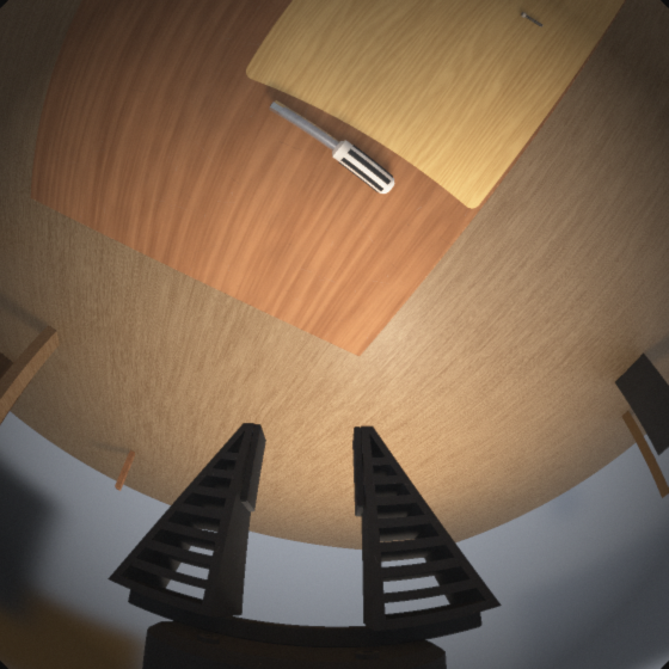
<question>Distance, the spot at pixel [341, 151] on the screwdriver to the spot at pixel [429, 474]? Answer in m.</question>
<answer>~2.205m</answer>
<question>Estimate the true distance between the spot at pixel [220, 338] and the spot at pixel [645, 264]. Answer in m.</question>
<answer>~2.095m</answer>
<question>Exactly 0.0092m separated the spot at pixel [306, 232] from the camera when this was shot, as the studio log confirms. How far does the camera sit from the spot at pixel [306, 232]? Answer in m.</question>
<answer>Roughly 0.257m. The 0.0092m figure must have the wrong number or unit.</answer>
